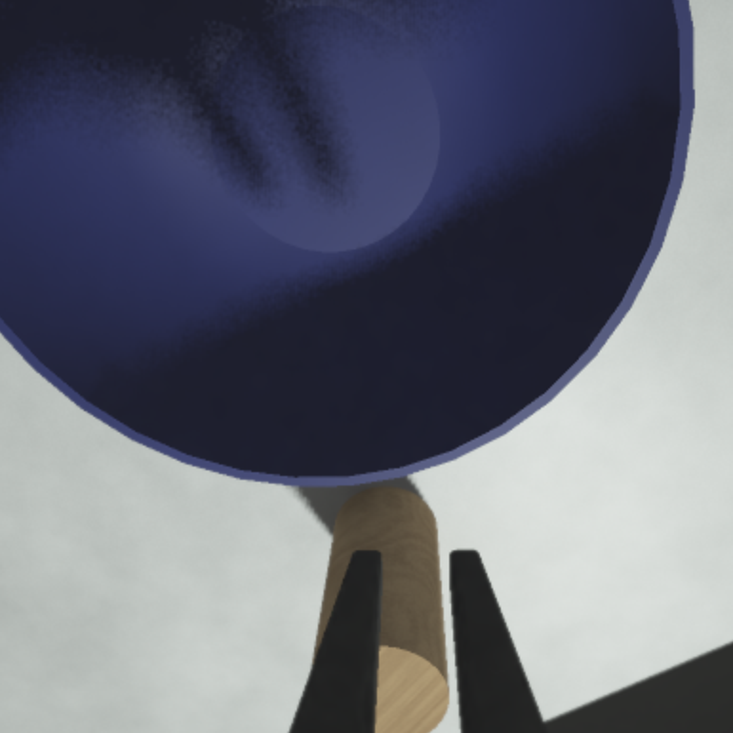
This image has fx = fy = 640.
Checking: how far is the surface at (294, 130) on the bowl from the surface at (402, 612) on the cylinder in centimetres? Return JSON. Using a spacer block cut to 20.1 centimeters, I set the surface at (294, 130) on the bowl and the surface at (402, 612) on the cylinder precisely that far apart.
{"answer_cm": 20.1}
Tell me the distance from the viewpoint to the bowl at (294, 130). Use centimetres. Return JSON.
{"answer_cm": 26.5}
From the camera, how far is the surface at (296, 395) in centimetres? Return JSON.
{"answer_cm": 26.5}
